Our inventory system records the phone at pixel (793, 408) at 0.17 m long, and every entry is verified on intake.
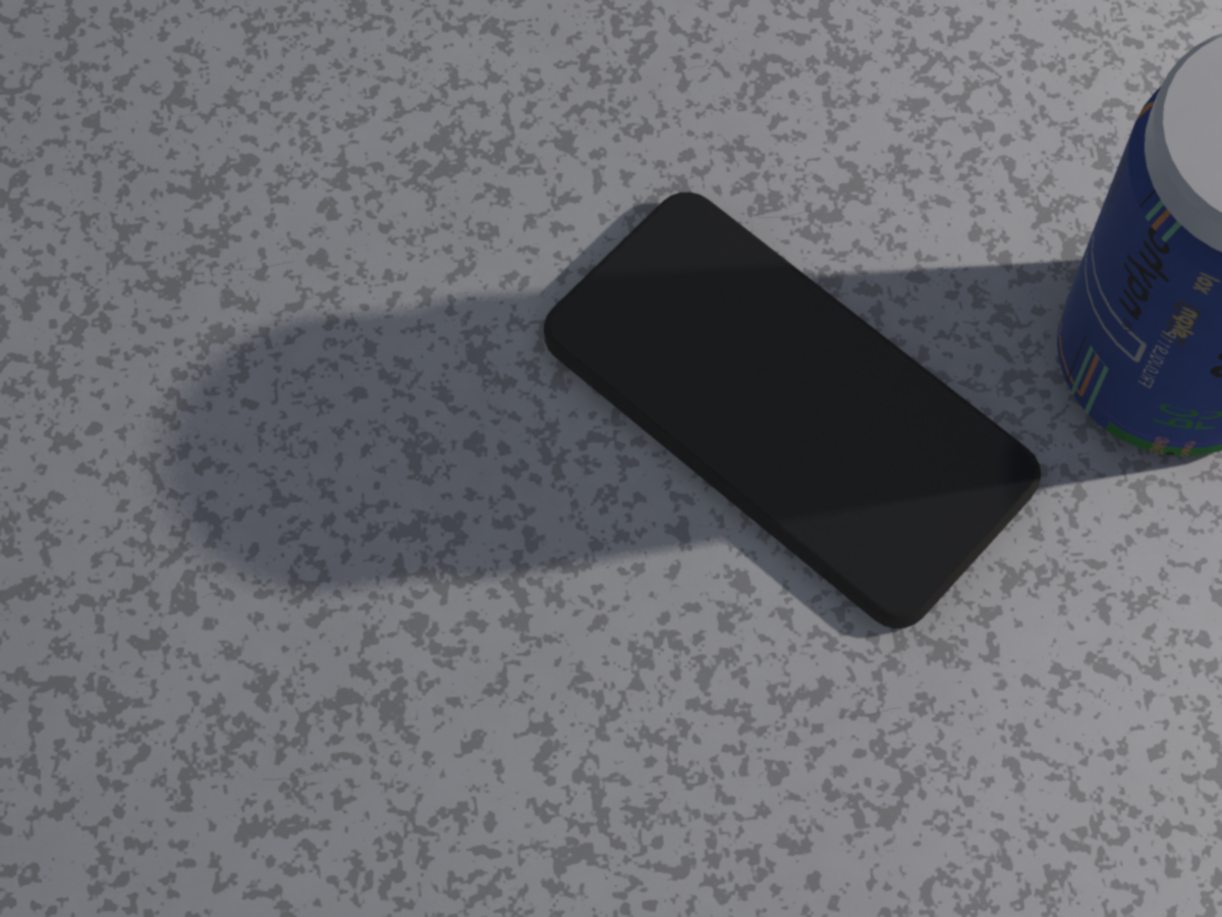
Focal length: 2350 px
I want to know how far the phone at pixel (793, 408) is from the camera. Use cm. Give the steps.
Actual span = 17.0 cm (from the question)
Edges: (609, 253), (978, 556)
Span in pixels = √((978 - 609)² + (556 - 253)²) = 477 px
Distance from the camera = focal length · actual span / span in pixels = 2350 · 17.0 / 477 = 83.8 cm
